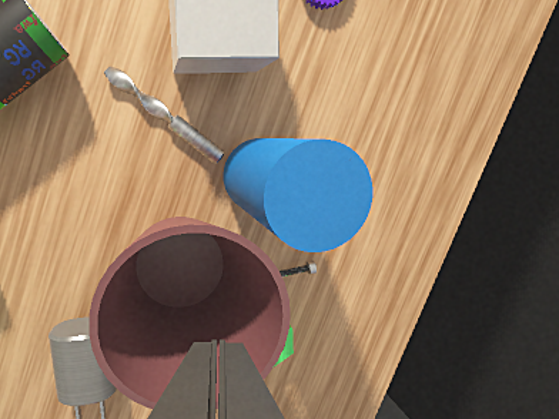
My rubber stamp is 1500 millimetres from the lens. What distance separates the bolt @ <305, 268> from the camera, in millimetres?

244 millimetres.

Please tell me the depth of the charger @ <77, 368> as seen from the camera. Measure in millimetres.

196 millimetres.

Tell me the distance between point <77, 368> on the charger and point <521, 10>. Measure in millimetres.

302 millimetres.

